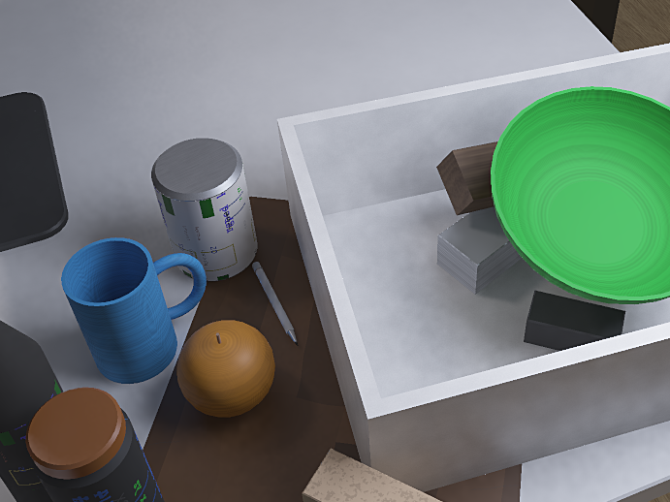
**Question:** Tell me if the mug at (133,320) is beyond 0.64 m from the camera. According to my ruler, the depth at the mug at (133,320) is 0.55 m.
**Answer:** no

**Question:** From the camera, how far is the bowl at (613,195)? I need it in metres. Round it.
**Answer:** 0.58 m

